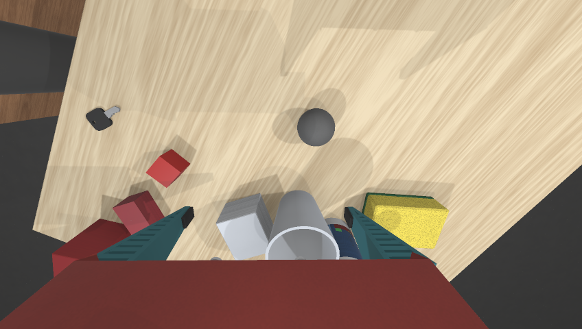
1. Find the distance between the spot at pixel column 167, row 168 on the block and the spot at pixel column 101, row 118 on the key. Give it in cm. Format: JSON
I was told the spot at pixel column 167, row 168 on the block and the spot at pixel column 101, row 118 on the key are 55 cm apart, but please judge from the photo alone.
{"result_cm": 9.9}
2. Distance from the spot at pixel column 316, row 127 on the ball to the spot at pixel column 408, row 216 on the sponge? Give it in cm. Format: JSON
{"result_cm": 16.8}
